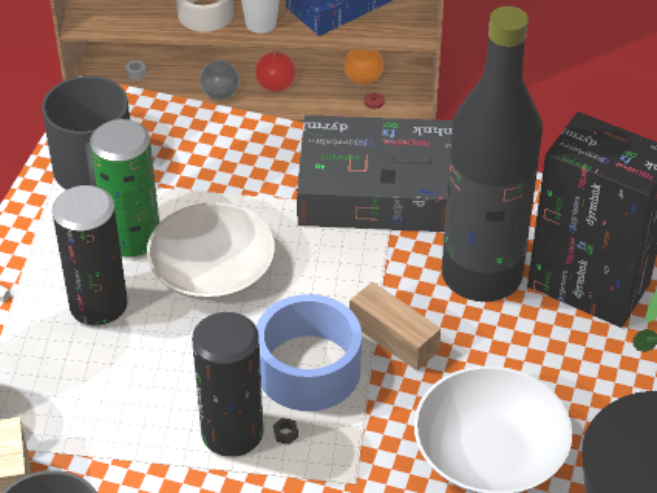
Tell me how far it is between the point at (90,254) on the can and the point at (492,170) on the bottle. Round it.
It comes to 0.3m.
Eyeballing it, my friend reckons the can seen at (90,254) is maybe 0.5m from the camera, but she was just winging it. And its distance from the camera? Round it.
Roughly 1.4m from the viewpoint.
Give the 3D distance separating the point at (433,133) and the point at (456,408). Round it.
I get 0.3m.
